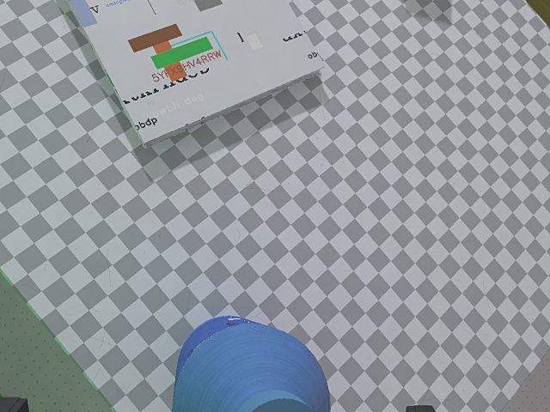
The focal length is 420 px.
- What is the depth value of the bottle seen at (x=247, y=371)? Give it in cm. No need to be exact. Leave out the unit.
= 16
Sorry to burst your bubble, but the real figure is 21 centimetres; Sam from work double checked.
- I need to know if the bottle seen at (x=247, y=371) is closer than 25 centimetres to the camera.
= yes
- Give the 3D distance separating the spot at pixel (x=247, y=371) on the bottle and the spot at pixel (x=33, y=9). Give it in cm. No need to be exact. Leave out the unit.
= 42
